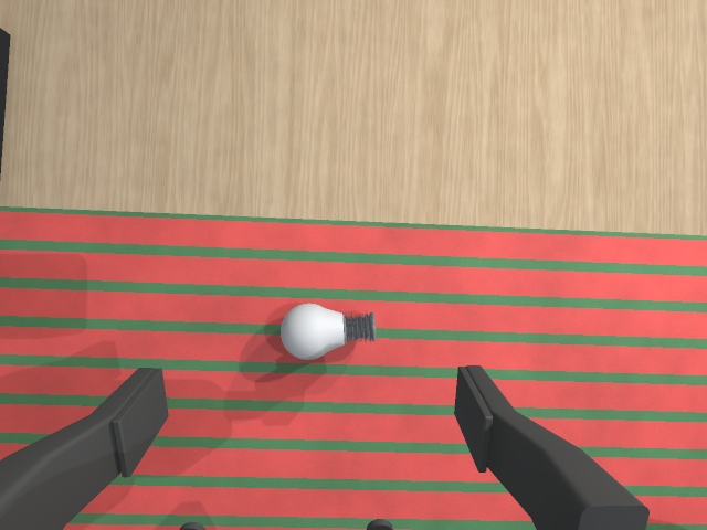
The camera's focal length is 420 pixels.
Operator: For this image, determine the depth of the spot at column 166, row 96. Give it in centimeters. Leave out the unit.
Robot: 93
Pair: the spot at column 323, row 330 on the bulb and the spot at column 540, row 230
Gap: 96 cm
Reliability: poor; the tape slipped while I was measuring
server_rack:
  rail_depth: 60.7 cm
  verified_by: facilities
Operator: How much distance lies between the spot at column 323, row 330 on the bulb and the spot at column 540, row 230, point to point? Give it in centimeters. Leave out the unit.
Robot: 14.4
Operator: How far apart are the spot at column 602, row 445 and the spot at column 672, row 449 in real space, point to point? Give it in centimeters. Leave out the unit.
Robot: 4.2
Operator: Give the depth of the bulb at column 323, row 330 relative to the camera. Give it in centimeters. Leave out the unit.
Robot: 21.4
